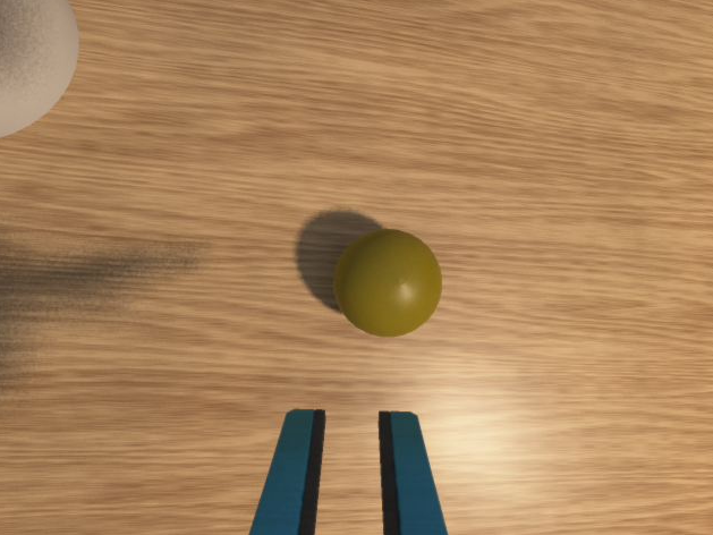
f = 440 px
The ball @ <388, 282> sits 6.2 inches from the camera.
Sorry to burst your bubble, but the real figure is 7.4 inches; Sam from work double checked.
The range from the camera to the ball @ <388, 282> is 7.4 inches.
